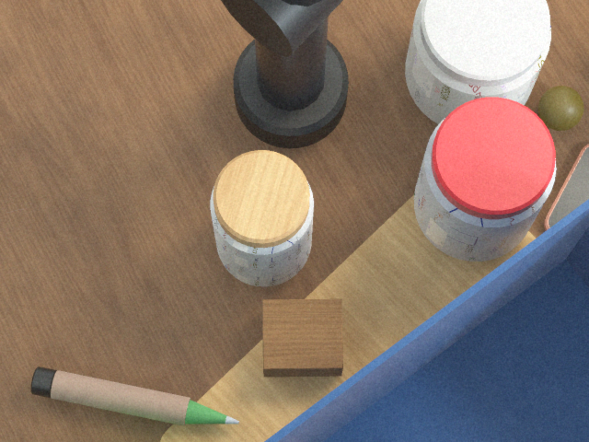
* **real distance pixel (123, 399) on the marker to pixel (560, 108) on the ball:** 13.5 inches.
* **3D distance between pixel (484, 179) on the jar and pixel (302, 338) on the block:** 6.2 inches.
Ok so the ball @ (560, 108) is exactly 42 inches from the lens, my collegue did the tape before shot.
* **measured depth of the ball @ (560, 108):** 42 inches.
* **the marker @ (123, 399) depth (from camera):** 40.4 inches.
